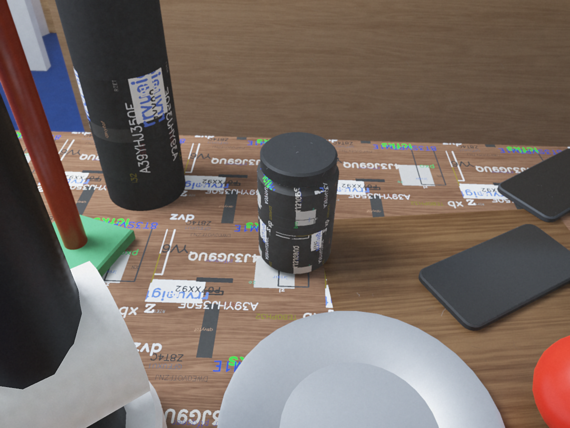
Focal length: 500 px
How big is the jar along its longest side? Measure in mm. 132
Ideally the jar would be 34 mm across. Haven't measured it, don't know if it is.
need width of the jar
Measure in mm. 68
